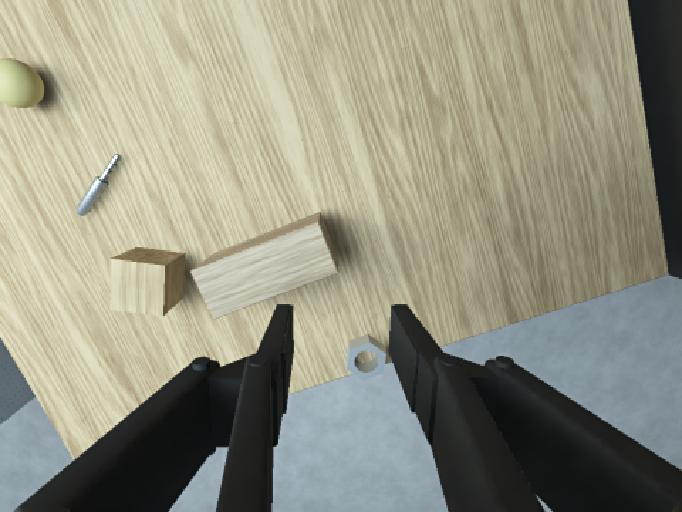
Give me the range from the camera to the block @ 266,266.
It's roughly 31.6 cm from the lens.
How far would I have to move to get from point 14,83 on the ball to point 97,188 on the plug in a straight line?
10.1 cm or so.
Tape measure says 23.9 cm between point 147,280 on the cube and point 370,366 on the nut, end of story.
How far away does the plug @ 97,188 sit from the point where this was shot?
It's 35.3 cm away.
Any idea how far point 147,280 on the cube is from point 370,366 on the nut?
Using the given value, 23.9 cm.
